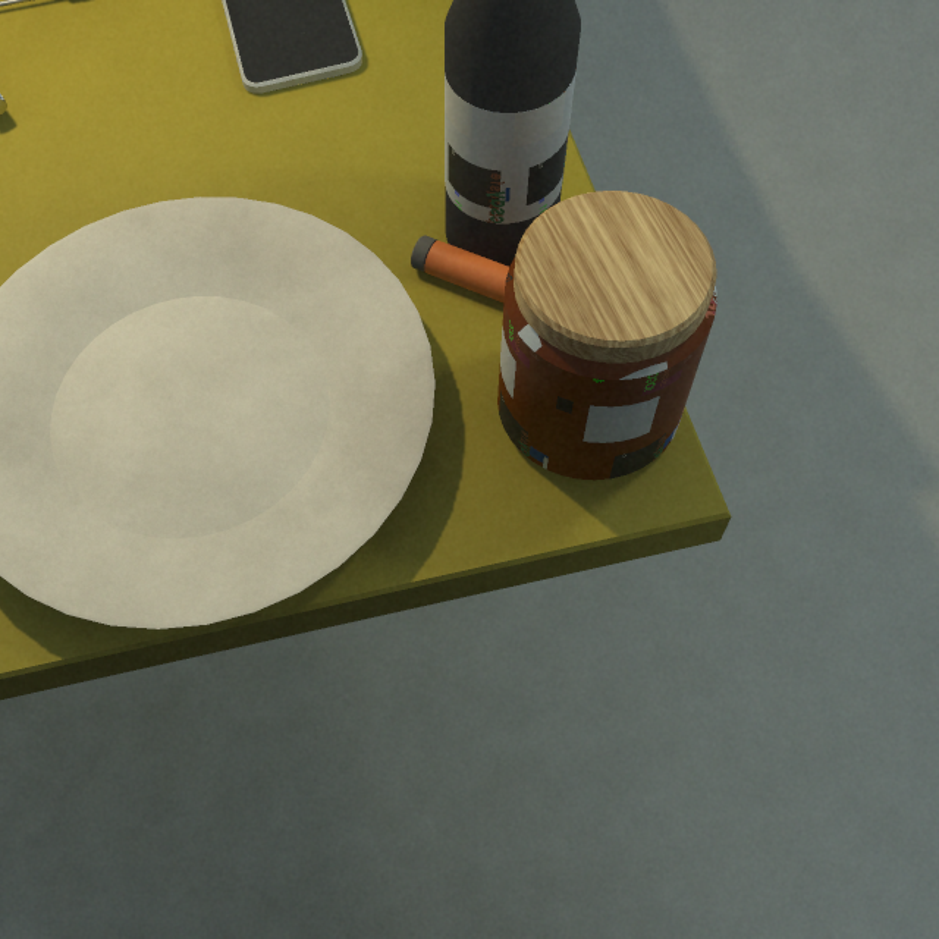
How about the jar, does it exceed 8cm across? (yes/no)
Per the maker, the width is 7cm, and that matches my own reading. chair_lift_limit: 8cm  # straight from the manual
No
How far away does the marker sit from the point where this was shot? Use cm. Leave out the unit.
51
